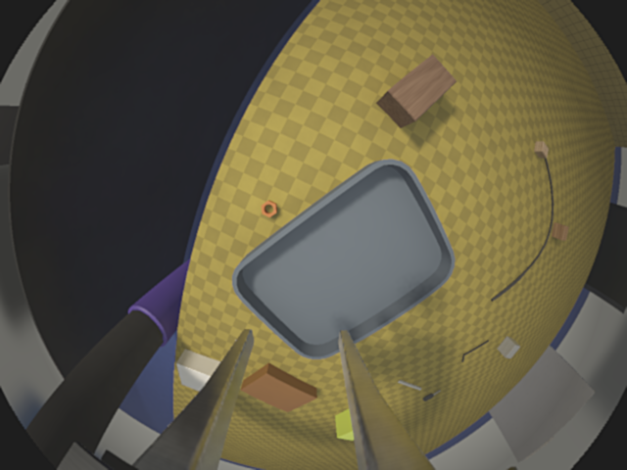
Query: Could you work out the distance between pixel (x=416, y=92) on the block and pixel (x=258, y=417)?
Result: roughly 64.1 cm
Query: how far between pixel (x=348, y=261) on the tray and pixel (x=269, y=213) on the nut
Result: roughly 10.7 cm
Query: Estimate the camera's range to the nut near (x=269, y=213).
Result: roughly 23.2 cm
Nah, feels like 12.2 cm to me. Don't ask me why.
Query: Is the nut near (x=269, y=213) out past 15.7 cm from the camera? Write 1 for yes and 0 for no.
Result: 1
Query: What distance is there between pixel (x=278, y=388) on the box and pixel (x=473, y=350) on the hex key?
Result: roughly 38.5 cm
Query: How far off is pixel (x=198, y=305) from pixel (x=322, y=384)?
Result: roughly 25.1 cm
